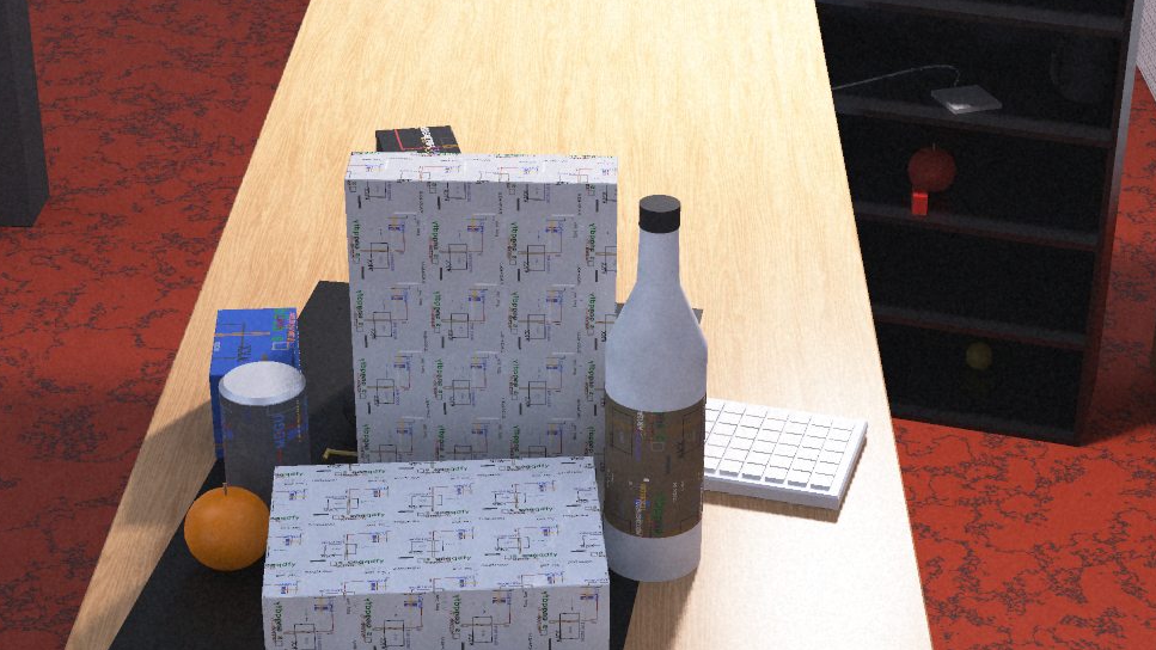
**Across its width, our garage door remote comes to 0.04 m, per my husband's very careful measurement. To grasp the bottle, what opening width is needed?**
0.07 m.

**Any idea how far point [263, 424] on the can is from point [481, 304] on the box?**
0.19 m.

